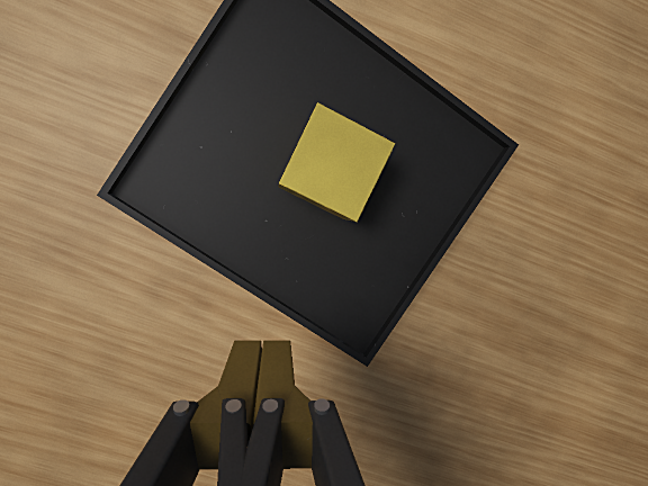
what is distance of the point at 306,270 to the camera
27 cm
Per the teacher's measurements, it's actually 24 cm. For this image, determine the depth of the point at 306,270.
24 cm
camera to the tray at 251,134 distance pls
22.9 cm
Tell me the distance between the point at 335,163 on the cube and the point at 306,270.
7.2 cm
